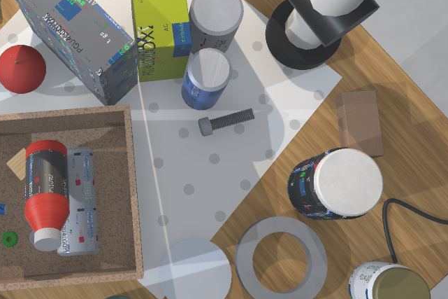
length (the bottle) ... 5.2in
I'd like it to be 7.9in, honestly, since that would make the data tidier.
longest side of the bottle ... 5.2in
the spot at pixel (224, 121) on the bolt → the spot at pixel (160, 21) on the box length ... 7.8in
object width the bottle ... 2in
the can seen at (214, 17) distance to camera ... 30.6in
